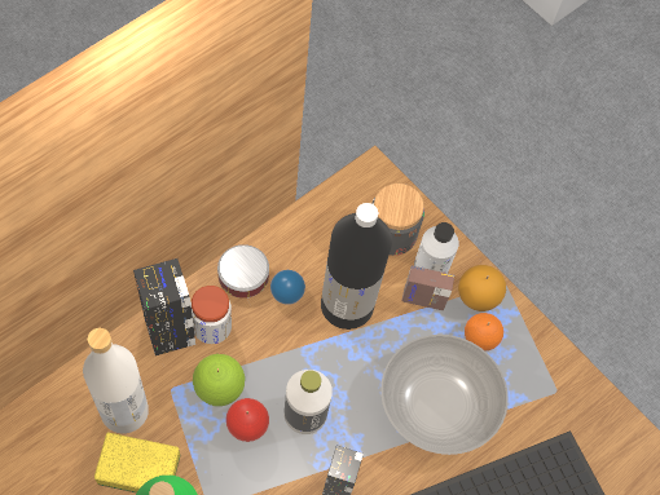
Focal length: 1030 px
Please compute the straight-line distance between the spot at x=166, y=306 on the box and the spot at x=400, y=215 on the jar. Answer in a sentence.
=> Going straight from the spot at x=166, y=306 on the box to the spot at x=400, y=215 on the jar covers 0.42 metres.
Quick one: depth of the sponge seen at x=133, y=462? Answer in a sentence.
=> The distance from the camera to the sponge seen at x=133, y=462 is 1.55 metres.
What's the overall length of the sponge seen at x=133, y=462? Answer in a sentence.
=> The longest visible dimension of the sponge seen at x=133, y=462 is 0.12 metres.
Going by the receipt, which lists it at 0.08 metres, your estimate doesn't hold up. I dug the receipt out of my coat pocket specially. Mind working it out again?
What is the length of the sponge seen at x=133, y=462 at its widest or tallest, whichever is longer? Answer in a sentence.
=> The longest visible dimension of the sponge seen at x=133, y=462 is 0.08 metres.
